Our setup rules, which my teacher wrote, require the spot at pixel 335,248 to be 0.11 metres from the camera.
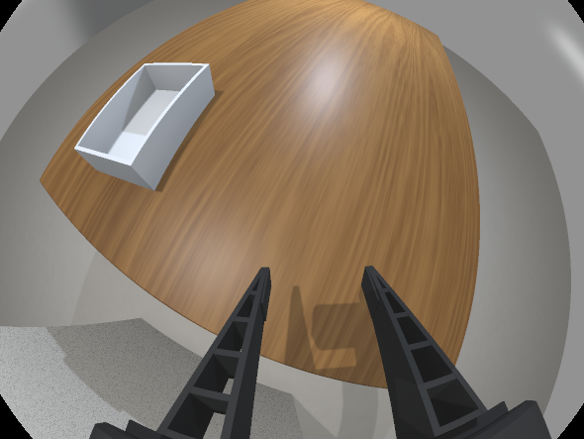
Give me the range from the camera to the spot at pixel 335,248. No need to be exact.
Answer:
0.21 metres
